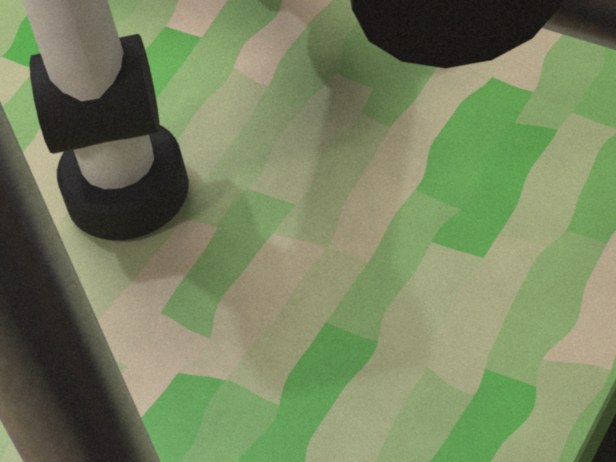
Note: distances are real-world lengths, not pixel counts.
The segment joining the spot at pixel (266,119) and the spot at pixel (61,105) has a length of 18 centimetres.
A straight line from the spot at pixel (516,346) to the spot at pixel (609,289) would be 7 centimetres long.
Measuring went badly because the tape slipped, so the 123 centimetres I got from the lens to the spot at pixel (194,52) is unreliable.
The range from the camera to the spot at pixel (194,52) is 132 centimetres.
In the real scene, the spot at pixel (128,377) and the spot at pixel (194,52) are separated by 28 centimetres, point to point.
